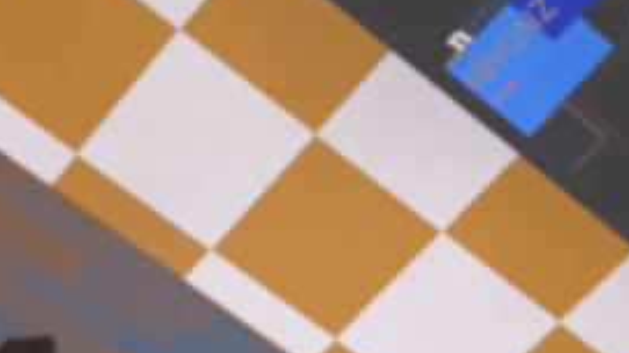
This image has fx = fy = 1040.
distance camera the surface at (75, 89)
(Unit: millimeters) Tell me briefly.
Relative to the camera, the surface at (75, 89) sits at a depth of 255 millimetres.

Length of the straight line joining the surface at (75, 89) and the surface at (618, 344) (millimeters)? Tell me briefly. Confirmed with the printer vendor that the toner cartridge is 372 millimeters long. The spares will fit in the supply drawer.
Straight-line distance, the surface at (75, 89) to the surface at (618, 344): 159 millimetres.

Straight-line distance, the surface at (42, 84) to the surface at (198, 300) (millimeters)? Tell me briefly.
From the surface at (42, 84) to the surface at (198, 300) it is 1010 millimetres.

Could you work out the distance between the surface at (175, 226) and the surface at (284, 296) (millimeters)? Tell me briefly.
The surface at (175, 226) and the surface at (284, 296) are 35 millimetres apart.

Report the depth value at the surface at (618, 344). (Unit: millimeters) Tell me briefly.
Relative to the camera, the surface at (618, 344) sits at a depth of 285 millimetres.

